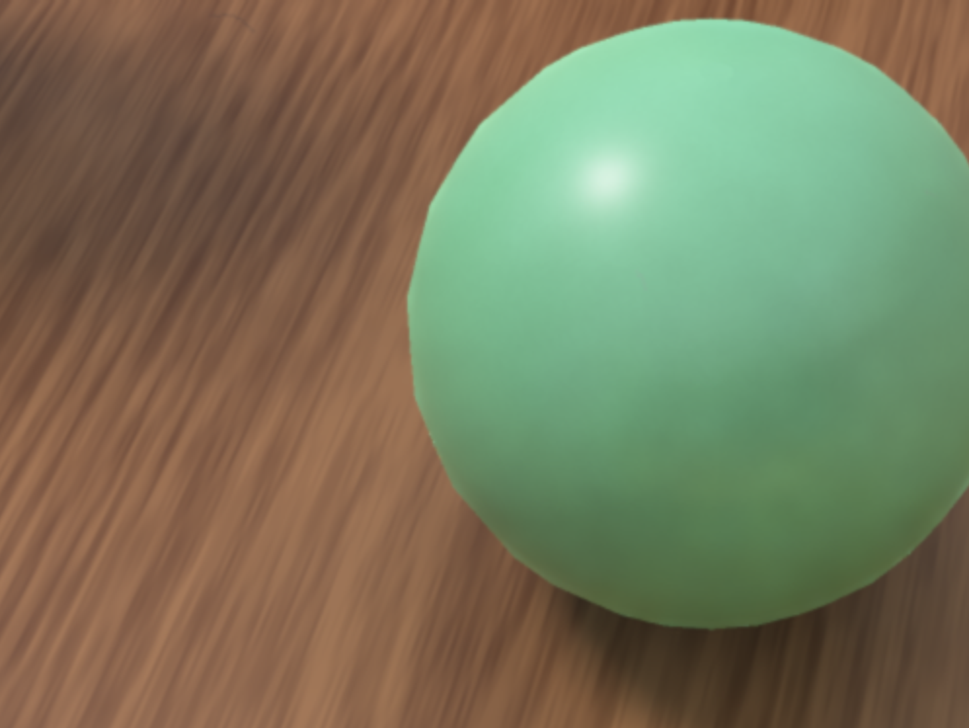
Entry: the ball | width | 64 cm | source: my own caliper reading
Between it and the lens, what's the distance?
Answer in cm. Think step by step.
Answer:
64 cm can't be right, so I'll go by the picture.
True size ≈ 6.4 cm
Edge pixels: (483, 522), (940, 126)
Apparent size = √((940 - 483)² + (522 - 126)²) = 605 px
Focal length ≈ 2750 px
Distance = focal length × true size / apparent size = 2750 × 6.4 / 605 = 29.1 cm
